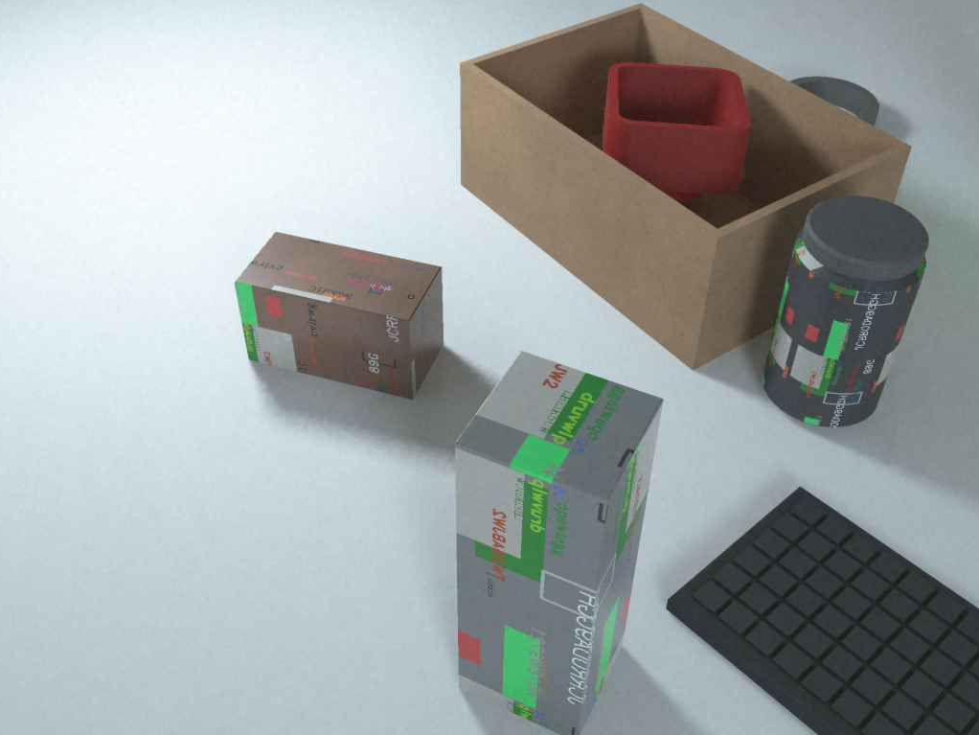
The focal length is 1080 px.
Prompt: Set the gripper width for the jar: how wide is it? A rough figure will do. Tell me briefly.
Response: Around 8 centimetres across.

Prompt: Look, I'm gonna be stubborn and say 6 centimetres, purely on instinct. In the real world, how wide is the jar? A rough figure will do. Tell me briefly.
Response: Maybe 8 centimetres.

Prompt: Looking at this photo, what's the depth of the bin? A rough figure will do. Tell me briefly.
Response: That's 81 centimetres.

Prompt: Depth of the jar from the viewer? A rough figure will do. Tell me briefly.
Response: I'd estimate 68 centimetres.

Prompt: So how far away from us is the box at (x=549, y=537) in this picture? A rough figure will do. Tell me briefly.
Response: 48 centimetres, roughly.

